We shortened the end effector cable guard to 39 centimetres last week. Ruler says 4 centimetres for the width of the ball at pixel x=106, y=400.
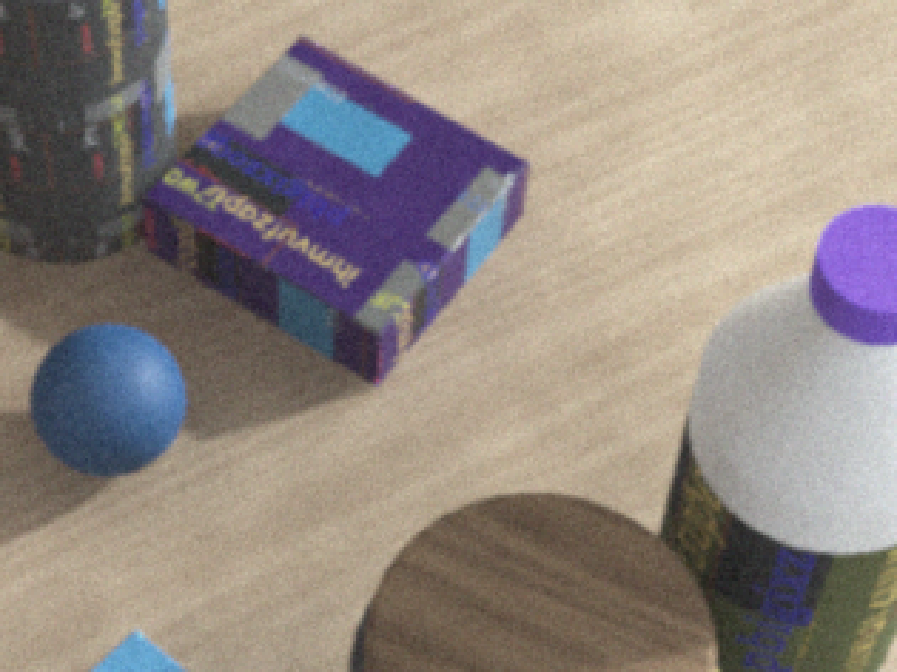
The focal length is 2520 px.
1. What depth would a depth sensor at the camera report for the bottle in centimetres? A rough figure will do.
56 centimetres from the camera.
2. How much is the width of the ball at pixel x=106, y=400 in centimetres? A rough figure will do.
Based on your figure, 4 centimetres.
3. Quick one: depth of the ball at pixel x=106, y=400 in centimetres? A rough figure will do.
It's 65 centimetres away.
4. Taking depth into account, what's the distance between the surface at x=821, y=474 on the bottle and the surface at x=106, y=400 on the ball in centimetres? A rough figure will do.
I get 20 centimetres.
